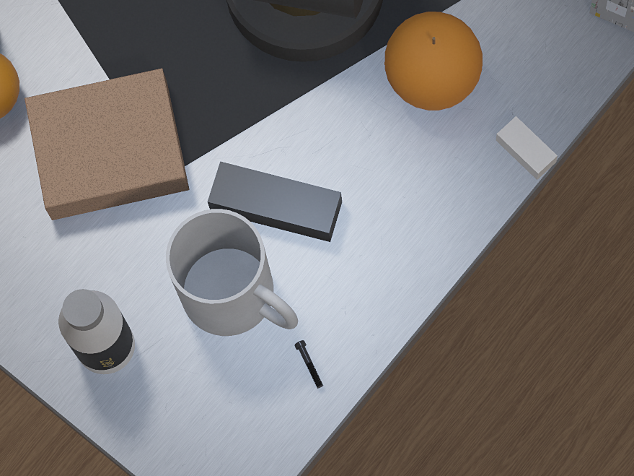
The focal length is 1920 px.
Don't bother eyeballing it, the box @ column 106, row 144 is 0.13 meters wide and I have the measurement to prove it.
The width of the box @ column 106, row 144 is 0.13 meters.
